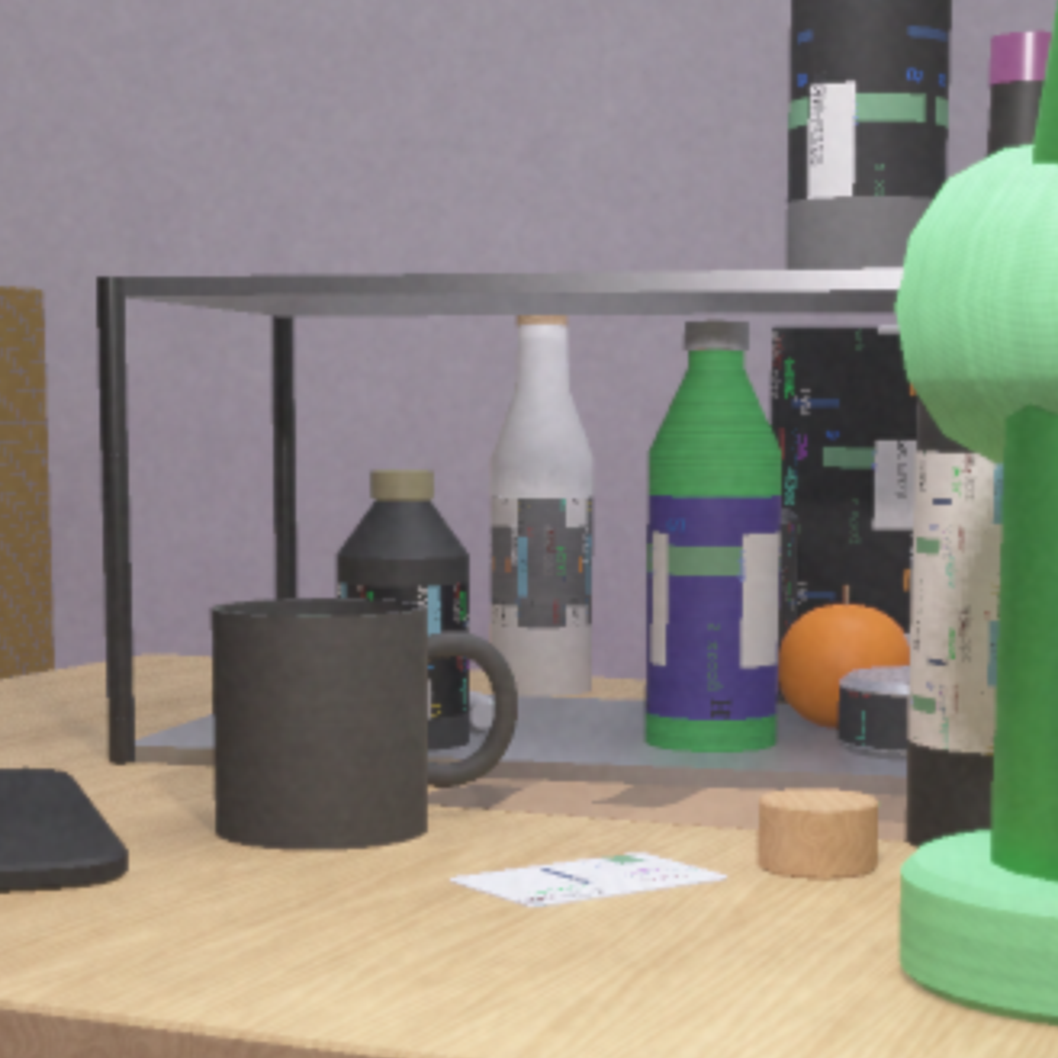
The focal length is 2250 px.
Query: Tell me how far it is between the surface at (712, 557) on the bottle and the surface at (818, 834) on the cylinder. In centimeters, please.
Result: 25.9
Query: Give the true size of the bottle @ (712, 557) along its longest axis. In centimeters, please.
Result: 19.6
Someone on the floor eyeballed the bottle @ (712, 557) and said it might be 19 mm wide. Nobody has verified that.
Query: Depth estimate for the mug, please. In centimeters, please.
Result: 84.6
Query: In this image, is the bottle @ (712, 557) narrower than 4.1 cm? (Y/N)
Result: N
